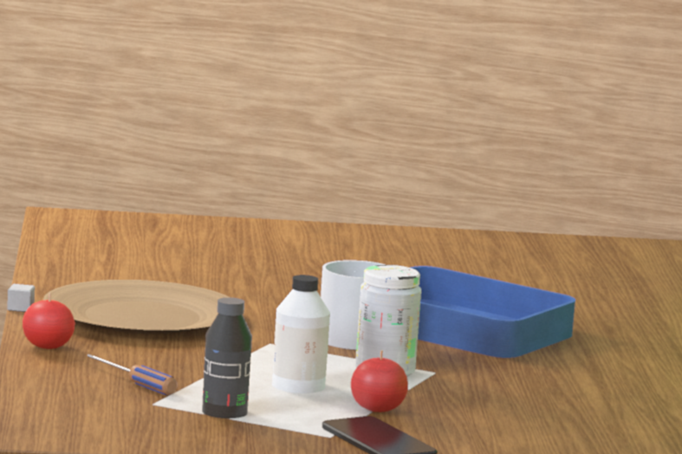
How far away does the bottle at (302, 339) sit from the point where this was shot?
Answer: 340 cm
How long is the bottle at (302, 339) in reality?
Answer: 14 cm
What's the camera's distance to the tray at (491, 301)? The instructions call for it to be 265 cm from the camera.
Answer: 383 cm
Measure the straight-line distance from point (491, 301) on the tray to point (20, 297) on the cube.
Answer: 61 cm
